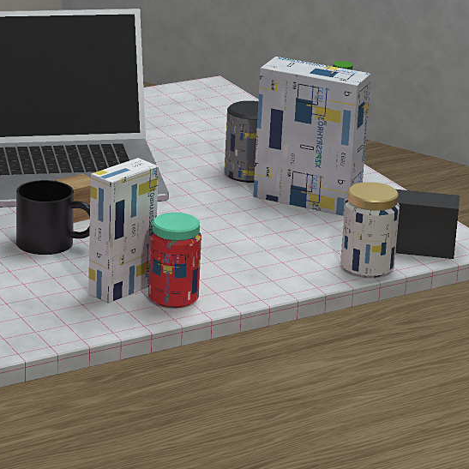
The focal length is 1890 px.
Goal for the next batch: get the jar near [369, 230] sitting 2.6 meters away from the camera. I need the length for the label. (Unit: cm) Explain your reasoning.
Depth: about 259.6 cm
Endpoints: (366, 277), (374, 182)
Apparent span = sqrt((374 - 366)^2 + (277 - 182)^2) = 95 px
True span = depth * apparent span / focal length = 259.6 * 95 / 1890 = 13.0 cm
